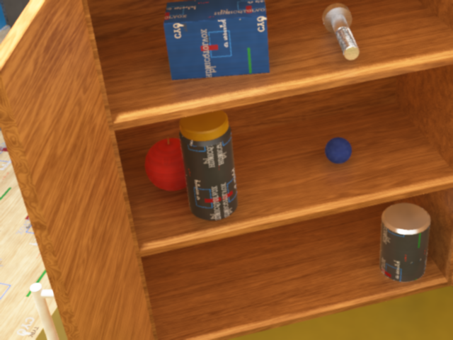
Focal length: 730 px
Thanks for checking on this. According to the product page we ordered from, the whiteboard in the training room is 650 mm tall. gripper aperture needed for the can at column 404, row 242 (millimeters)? Maybe 72 mm.
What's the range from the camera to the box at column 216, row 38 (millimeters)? 899 mm or so.
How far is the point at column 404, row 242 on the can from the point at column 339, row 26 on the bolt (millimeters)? 362 mm or so.
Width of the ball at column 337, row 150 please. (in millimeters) Approximately 38 mm.
